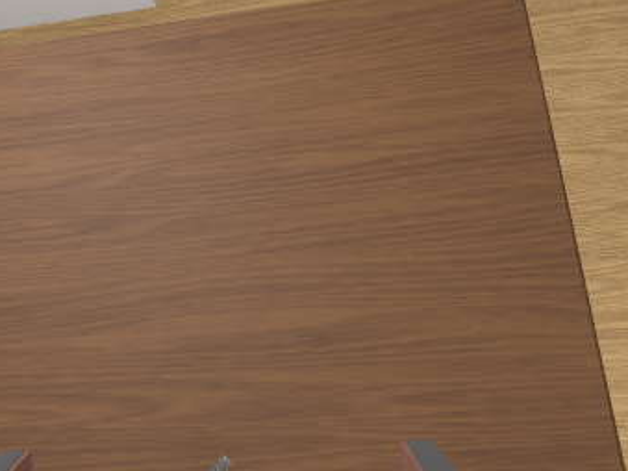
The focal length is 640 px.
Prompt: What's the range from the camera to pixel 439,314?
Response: Approx. 27.5 cm

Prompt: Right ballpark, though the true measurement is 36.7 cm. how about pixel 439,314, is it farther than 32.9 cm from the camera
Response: Yes

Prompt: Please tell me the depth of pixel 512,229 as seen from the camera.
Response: Approx. 38.7 cm

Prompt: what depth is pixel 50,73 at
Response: Approx. 48 cm

